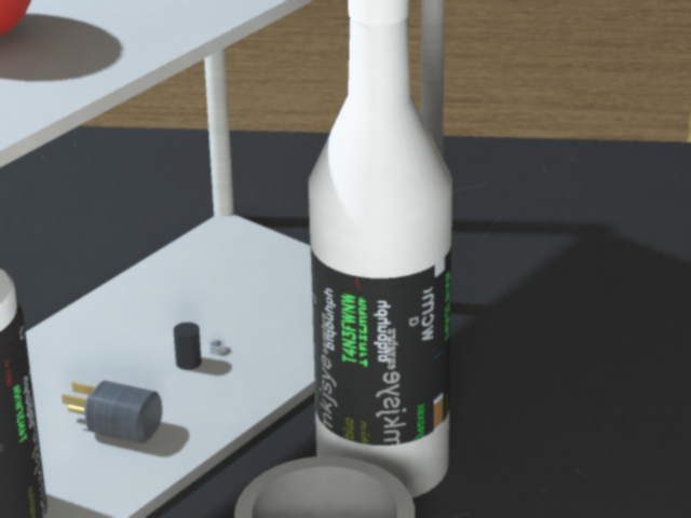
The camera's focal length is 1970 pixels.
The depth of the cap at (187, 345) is 119.7cm.
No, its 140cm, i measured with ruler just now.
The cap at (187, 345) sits 140cm from the camera.
